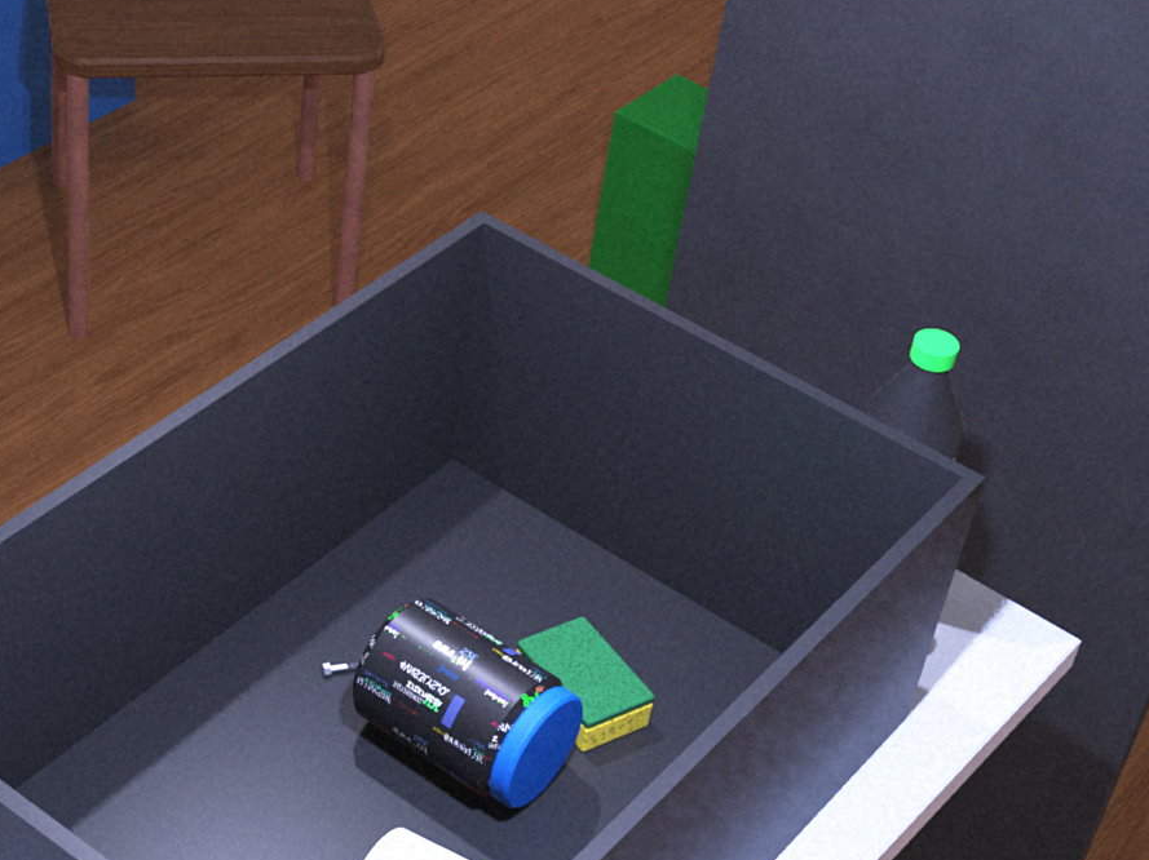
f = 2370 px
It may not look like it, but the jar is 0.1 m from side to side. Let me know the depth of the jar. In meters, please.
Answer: 1.7 m
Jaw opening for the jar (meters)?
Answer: 0.1 m
